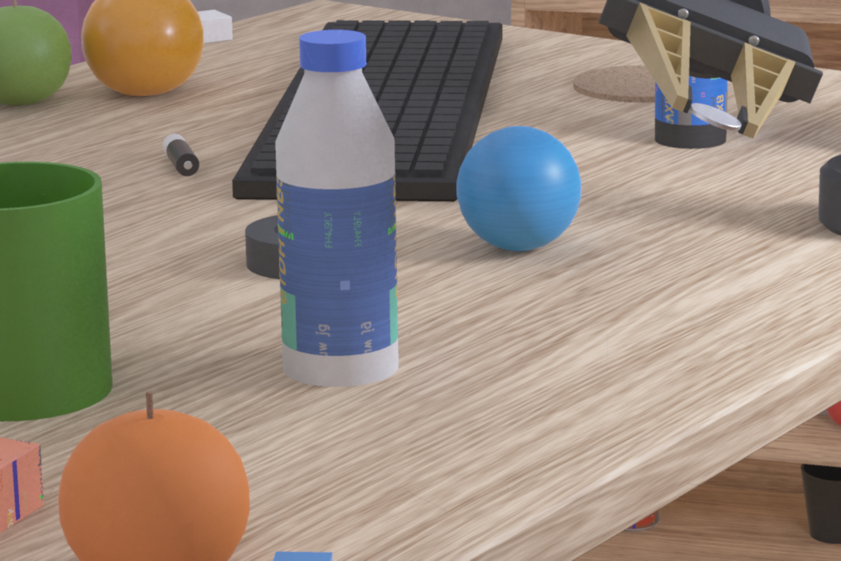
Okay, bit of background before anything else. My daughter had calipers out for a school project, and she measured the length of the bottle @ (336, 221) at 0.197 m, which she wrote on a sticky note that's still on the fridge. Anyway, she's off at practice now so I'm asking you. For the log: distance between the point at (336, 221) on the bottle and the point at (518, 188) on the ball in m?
0.25
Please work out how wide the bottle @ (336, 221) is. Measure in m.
0.065
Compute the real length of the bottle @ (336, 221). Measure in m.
0.197
